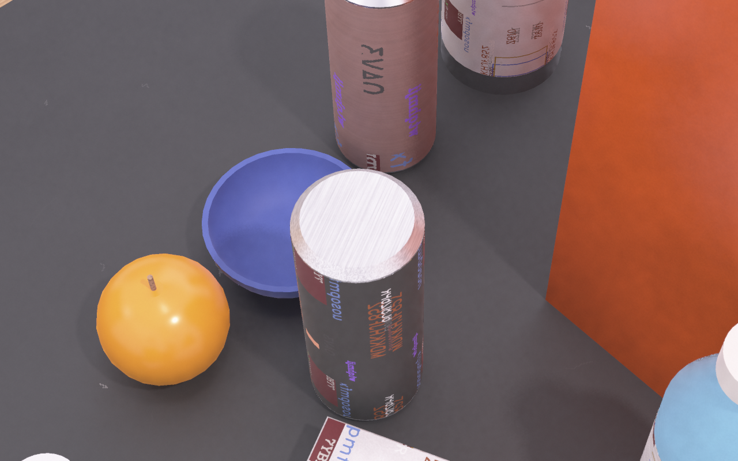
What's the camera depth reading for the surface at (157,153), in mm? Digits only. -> 705
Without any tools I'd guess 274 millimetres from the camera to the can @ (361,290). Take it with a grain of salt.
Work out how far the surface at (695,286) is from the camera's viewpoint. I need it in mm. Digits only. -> 539
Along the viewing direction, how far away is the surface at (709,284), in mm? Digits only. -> 530
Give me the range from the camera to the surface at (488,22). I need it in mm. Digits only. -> 674
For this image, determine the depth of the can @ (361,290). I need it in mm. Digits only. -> 514
